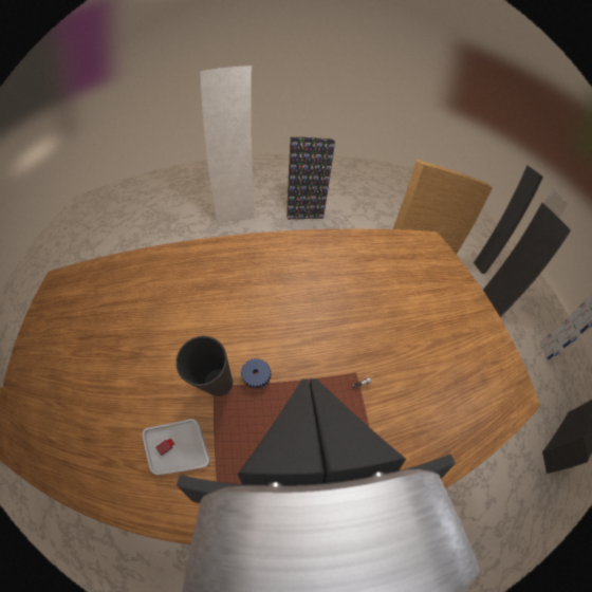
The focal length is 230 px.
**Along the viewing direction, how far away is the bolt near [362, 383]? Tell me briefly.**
It's 39.9 cm away.

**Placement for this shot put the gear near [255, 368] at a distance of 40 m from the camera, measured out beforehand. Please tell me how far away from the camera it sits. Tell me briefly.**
Roughly 39.8 cm. The 40 m figure must have the wrong number or unit.

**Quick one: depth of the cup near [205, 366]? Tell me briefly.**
About 38.1 cm.

